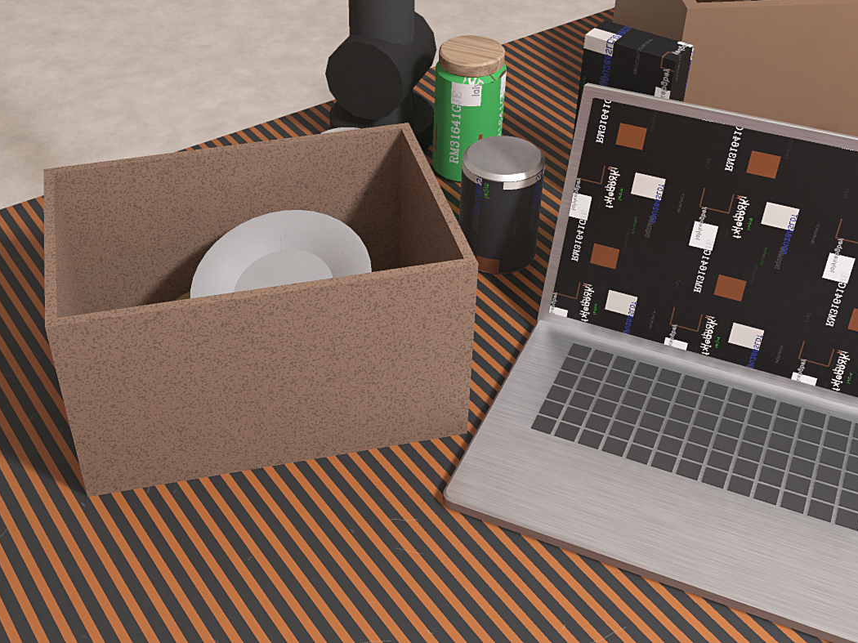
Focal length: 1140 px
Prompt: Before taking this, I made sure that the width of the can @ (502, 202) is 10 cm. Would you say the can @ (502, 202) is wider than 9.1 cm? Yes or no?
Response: yes

